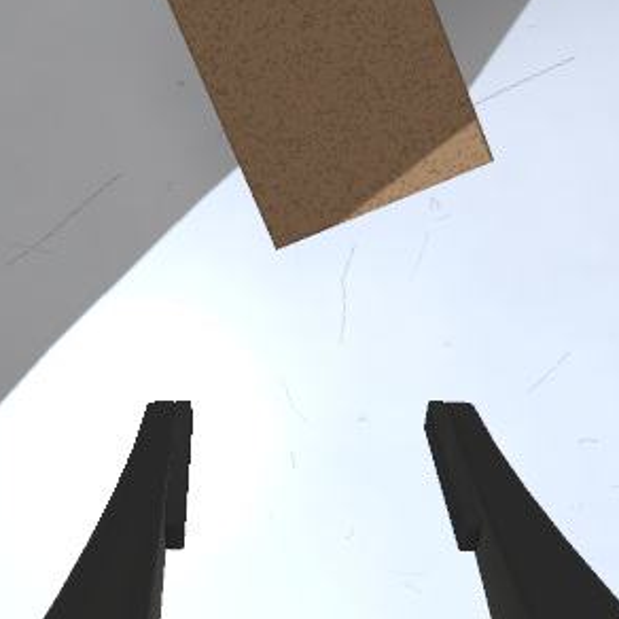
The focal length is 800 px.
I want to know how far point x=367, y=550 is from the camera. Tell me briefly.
About 29.3 cm from the camera.
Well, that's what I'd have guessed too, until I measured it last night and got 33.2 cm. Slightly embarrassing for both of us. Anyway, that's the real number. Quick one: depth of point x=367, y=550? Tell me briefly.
That's given as 33.2 cm.
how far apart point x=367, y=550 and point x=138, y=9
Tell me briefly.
Straight line: 22.7 cm.
